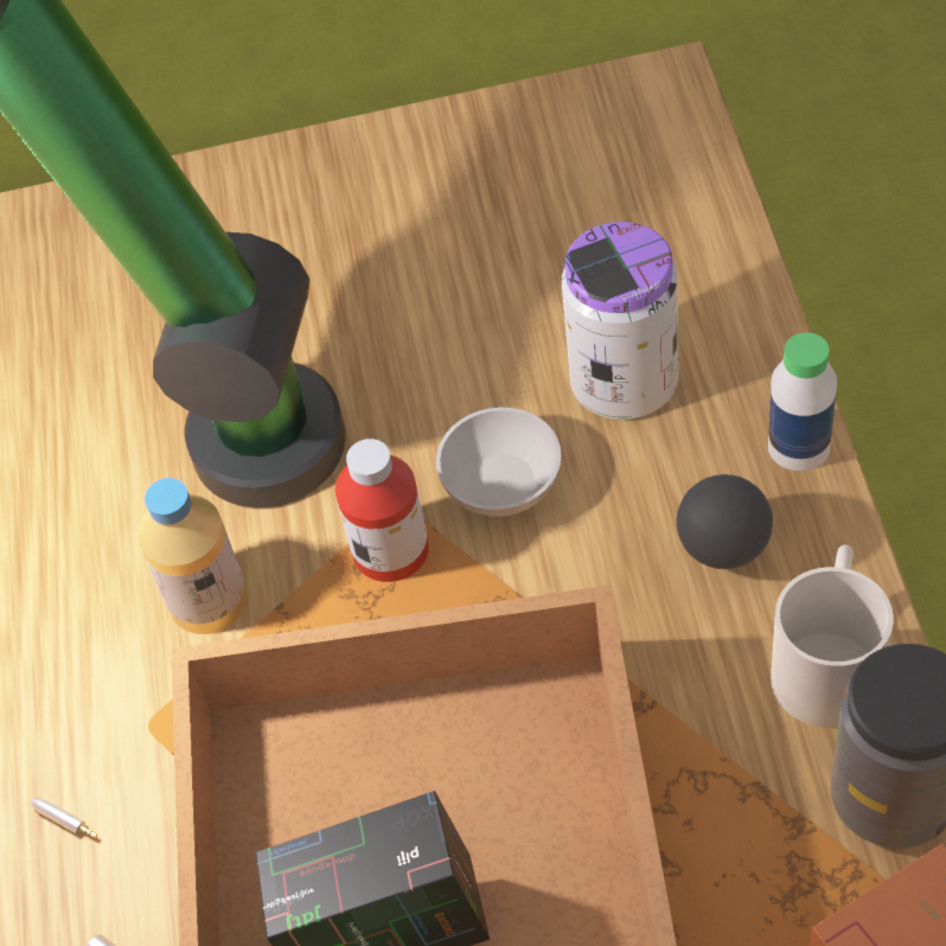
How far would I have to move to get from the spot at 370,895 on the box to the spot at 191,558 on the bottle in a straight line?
Roughly 28.4 centimetres.
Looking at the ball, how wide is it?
Just about 6.4 centimetres.
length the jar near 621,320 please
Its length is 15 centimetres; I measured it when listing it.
The answer is 15 centimetres.
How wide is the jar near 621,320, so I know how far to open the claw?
7.8 centimetres
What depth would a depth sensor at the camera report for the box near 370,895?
It's 113.8 centimetres away.
